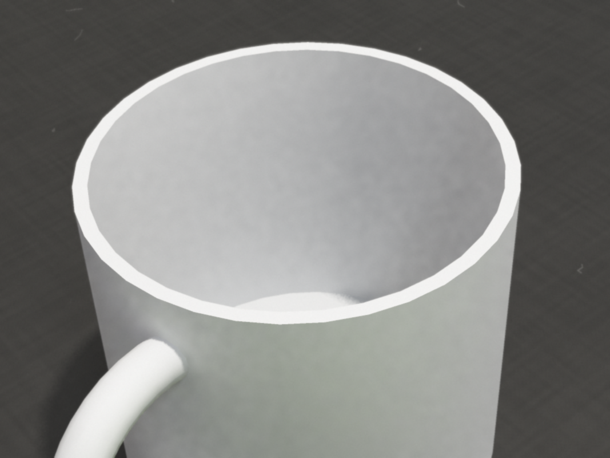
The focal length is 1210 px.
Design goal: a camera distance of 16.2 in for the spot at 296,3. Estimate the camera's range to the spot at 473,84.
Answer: about 16.1 in
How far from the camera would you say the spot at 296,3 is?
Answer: about 17.8 in
